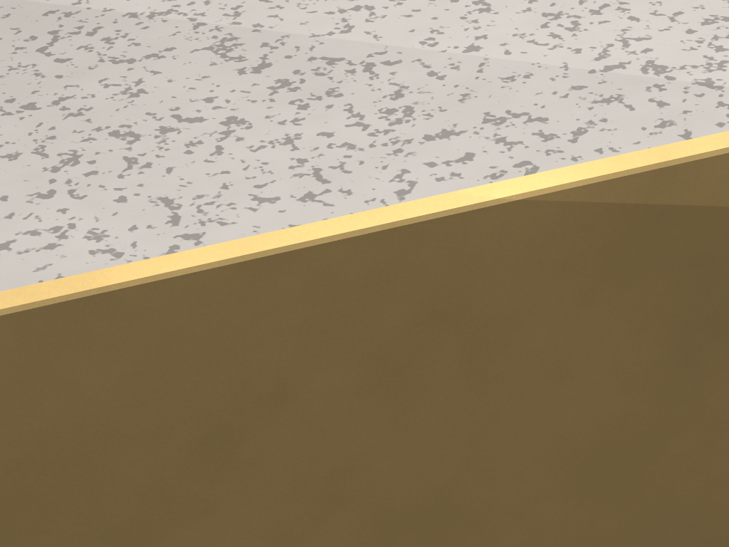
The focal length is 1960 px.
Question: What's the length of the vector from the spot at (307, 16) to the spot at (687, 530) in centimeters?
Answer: 58.8

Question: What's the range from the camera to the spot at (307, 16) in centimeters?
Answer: 112.3

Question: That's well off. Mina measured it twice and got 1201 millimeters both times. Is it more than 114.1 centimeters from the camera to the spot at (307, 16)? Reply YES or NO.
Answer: YES

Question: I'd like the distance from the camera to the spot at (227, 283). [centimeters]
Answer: 50

